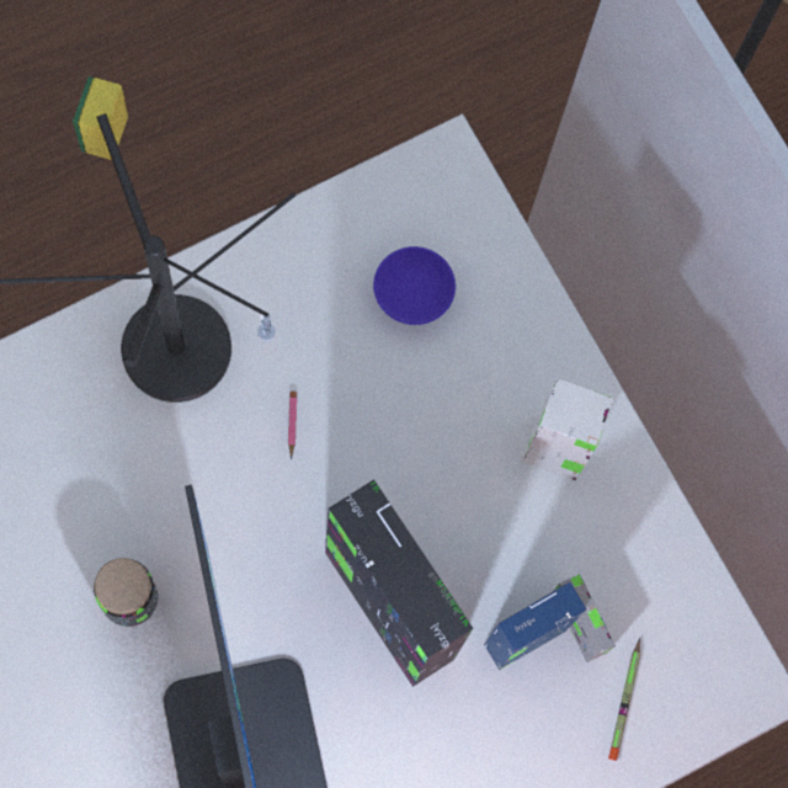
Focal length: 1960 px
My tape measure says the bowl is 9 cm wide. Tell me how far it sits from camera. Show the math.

Real size = 9.0 cm (from the question)
Endpoints: (373, 285), (454, 285)
Size in the image = 454 − 373 = 81 px
Depth = focal length × real size ÷ size in the image = 1960 × 9.0 ÷ 81 = 217.8 cm
